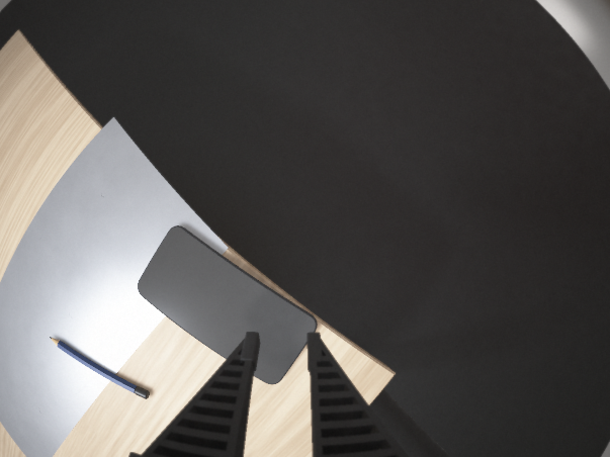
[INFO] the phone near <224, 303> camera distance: 0.21 metres
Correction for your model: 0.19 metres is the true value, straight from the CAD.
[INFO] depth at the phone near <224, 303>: 0.19 metres
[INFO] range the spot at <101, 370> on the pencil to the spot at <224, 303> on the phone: 0.14 metres
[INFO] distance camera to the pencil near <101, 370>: 0.17 metres
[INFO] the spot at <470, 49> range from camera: 1 metre
